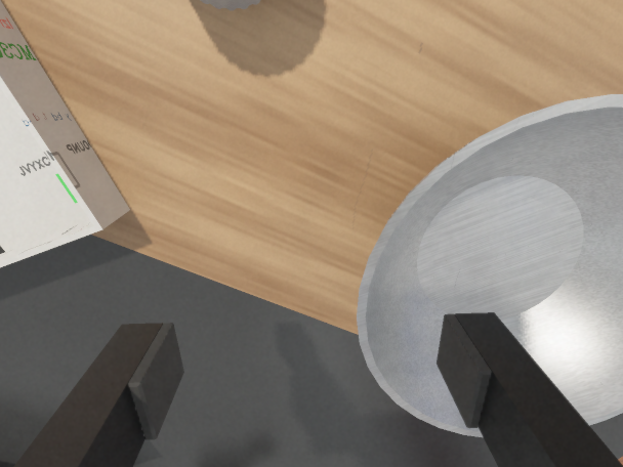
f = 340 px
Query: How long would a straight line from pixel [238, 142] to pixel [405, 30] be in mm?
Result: 70
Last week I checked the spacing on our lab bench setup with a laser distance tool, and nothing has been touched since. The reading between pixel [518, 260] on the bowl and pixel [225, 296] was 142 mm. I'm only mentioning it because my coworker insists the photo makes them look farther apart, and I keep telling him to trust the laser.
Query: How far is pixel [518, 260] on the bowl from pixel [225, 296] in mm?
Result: 142
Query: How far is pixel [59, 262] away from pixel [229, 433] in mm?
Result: 141
